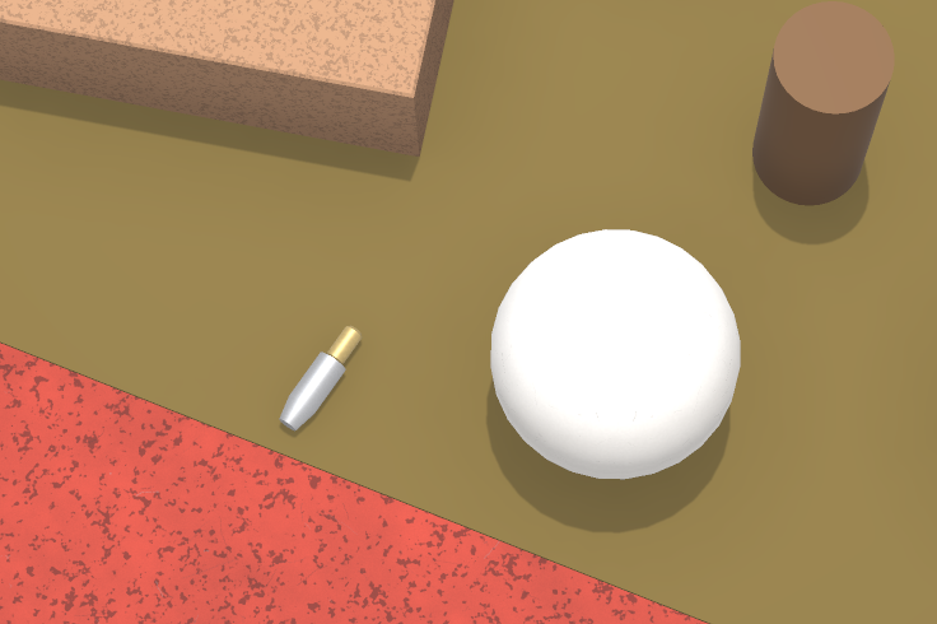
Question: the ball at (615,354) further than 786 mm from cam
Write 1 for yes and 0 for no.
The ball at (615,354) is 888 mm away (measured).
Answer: 1

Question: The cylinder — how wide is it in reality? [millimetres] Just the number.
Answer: 37

